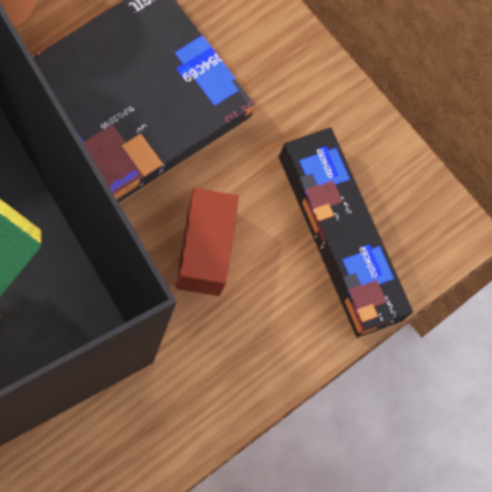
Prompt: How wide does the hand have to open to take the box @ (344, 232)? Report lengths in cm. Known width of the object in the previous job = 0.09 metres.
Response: 5.3 cm

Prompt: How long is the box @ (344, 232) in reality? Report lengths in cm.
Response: 19.3 cm

